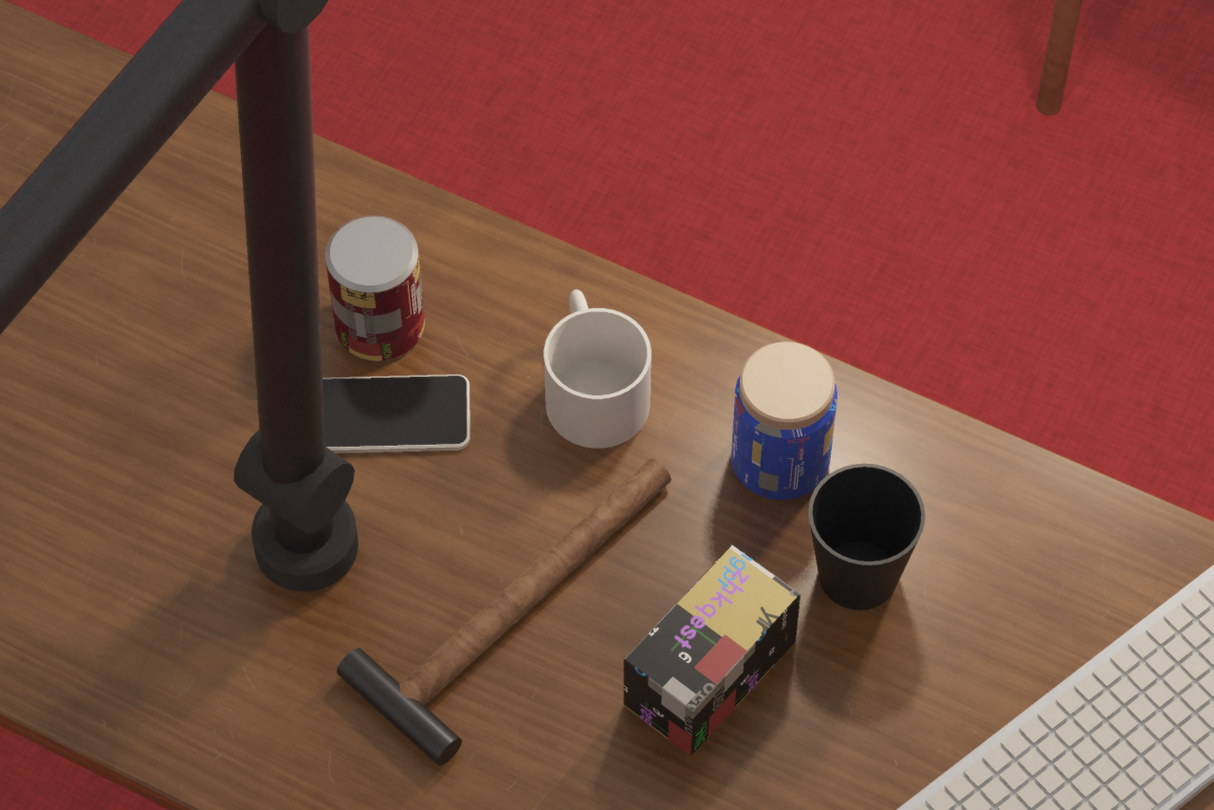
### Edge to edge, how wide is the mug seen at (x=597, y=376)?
approx. 0.09 meters

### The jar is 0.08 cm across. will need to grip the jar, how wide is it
That 0.08 cm doesn't fit this picture. I'd estimate 0.08 meters.

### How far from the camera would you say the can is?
approx. 2.46 meters

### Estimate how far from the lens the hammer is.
approx. 2.4 meters

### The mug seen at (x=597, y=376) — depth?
approx. 2.54 meters

